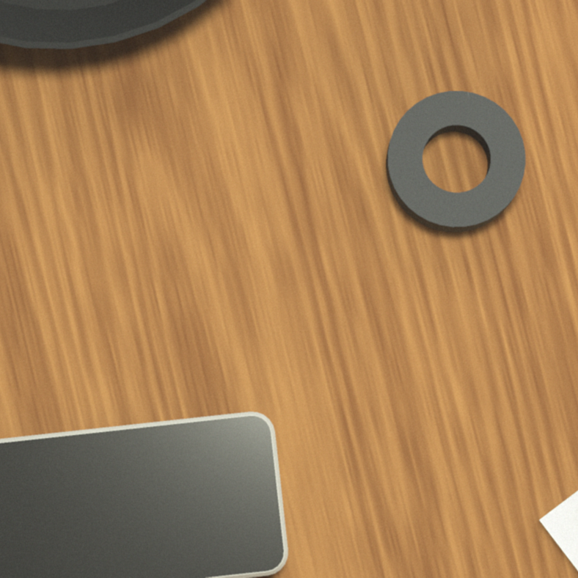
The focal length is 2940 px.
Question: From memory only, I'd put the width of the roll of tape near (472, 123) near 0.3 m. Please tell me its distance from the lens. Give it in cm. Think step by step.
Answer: Physical size ≈ 6.4 cm
Endpoints: (390, 139), (520, 183)
Size in pixels = √((520 − 390)² + (183 − 139)²) = 137 px
Distance = focal length × physical size / size in pixels = 2940 × 6.4 / 137 = 137.3 cm
